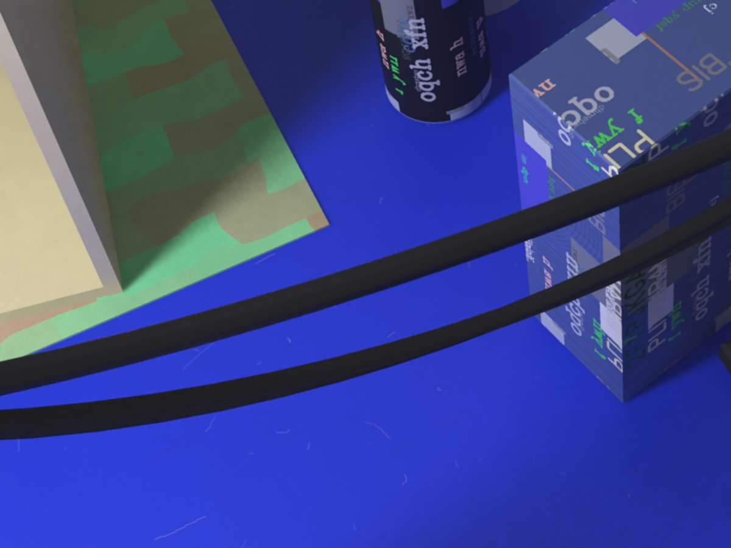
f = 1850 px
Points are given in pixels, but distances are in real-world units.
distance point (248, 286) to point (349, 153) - 0.088 meters.
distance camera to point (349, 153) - 0.908 meters.
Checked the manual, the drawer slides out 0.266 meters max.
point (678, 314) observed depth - 0.788 meters.
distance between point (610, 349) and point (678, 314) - 0.033 meters.
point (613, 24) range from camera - 0.707 meters.
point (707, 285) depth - 0.787 meters.
